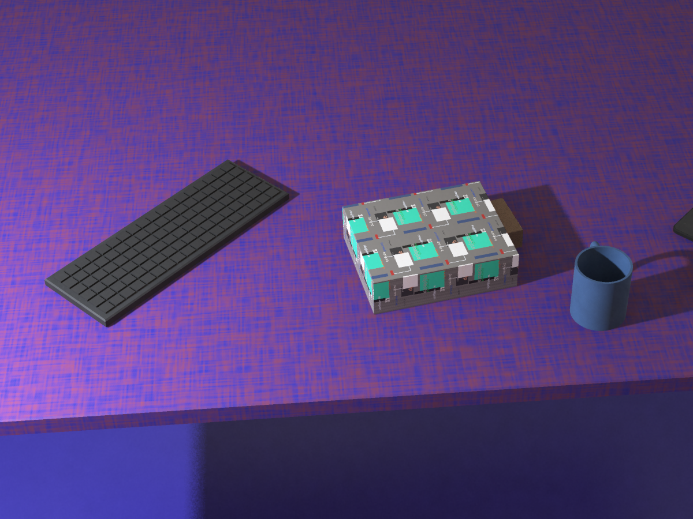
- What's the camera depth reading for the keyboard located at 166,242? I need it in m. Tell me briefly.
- The depth of the keyboard located at 166,242 is 1.98 m.
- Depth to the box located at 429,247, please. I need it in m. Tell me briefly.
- The distance between the lens and the box located at 429,247 is 1.89 m.
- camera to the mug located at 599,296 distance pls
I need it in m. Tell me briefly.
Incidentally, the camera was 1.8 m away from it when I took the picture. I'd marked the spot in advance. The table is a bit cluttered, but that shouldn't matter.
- The distance from the camera to the mug located at 599,296 is 1.8 m.
